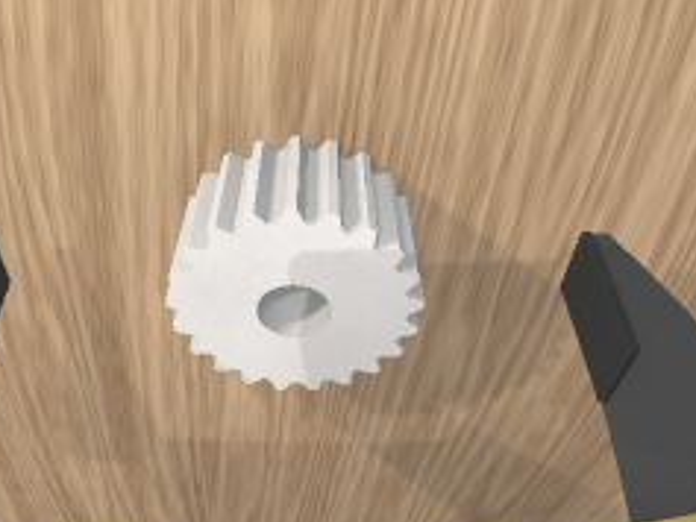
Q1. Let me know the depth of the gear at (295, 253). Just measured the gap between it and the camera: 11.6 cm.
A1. 11.6 cm

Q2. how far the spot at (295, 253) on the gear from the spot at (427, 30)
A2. 4.6 cm

